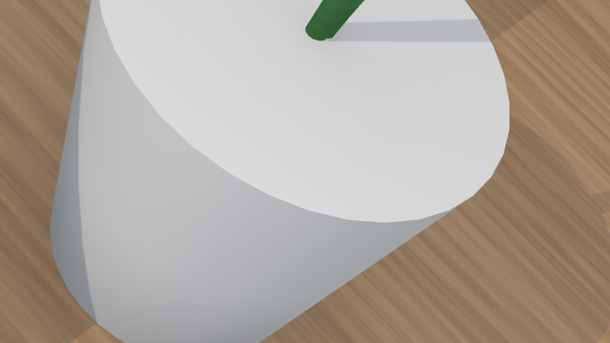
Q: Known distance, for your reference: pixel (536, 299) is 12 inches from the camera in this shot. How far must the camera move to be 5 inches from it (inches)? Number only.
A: 7
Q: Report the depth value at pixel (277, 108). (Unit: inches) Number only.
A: 7.9
